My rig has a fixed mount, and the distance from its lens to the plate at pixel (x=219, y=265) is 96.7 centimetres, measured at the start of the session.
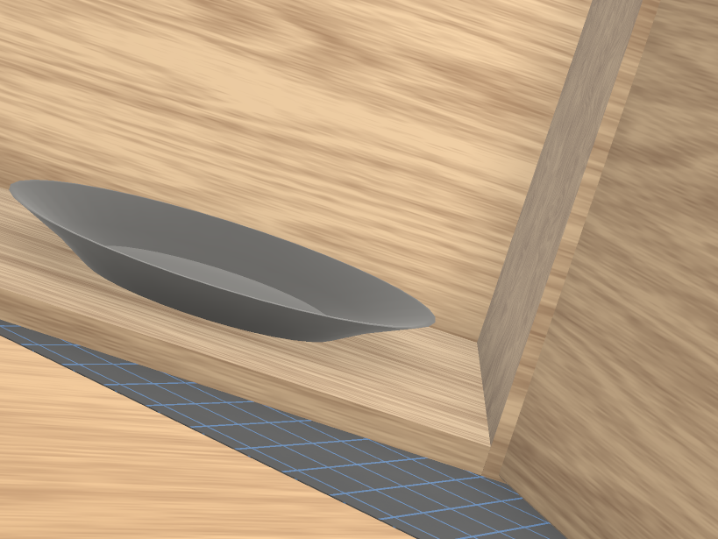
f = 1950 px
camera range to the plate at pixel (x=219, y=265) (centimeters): 96.7
